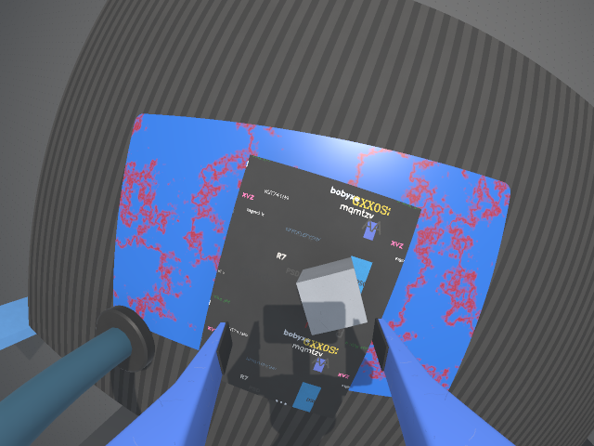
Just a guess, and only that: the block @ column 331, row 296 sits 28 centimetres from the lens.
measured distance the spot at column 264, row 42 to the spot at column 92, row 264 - 35 centimetres.
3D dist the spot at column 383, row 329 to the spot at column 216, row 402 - 29.5 centimetres.
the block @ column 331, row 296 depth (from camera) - 20.6 centimetres.
